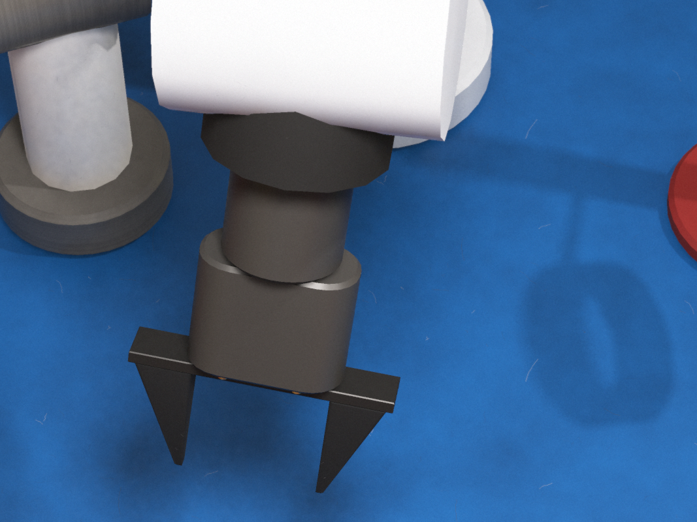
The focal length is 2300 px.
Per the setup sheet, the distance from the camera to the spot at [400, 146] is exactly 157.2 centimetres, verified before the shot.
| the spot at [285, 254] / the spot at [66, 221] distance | 39.4 centimetres |
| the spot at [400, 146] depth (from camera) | 157.2 centimetres |
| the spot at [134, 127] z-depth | 153.8 centimetres |
